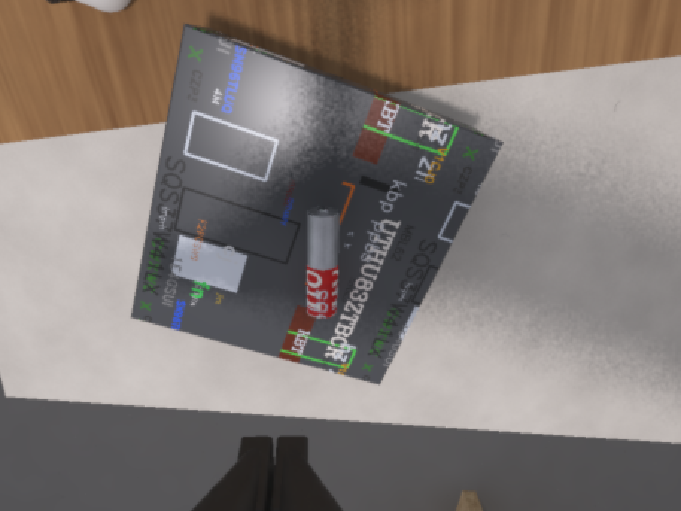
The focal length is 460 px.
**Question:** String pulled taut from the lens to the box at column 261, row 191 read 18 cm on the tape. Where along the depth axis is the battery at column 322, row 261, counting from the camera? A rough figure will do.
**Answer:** About 18 cm.

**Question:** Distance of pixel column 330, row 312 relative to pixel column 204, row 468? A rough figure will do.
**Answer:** About 142 cm.

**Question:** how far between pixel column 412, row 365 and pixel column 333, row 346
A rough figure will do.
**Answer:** About 8 cm.

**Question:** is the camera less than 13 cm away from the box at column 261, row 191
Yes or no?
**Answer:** No.

